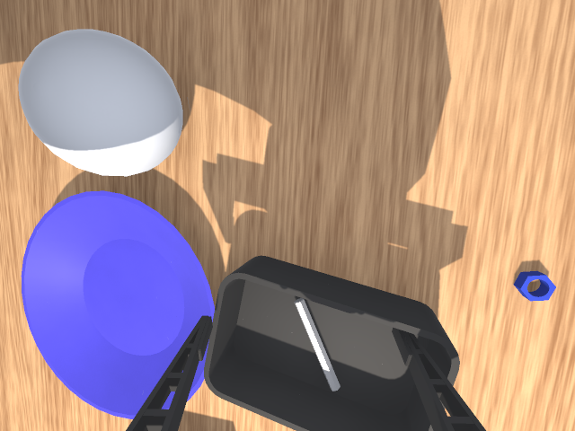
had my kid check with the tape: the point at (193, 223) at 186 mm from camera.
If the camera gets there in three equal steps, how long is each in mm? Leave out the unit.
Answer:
62
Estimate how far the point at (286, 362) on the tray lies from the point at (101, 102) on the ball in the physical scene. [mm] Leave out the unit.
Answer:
174
